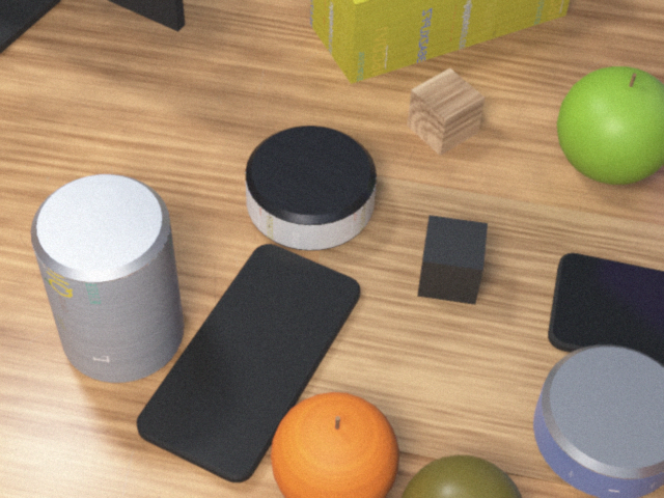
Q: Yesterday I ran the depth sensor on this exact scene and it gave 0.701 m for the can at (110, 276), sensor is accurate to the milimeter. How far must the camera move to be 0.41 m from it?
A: 0.291 m
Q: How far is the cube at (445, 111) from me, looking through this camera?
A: 0.915 m
